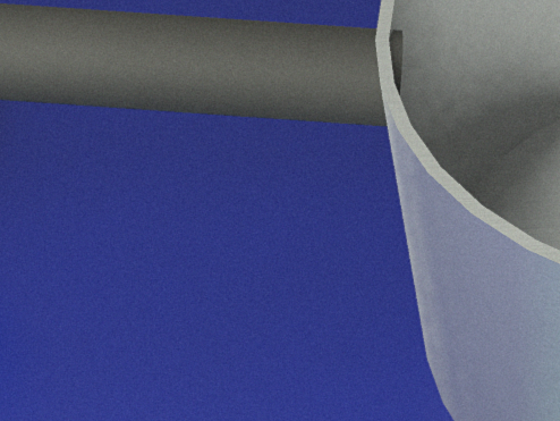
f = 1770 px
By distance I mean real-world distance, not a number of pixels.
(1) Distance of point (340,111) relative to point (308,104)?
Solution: roughly 0.7 cm
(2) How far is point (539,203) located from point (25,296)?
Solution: roughly 14.2 cm
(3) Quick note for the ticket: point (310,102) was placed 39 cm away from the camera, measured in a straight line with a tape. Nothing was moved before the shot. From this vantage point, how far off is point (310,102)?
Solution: 39 cm
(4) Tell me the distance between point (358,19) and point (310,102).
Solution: roughly 15.7 cm
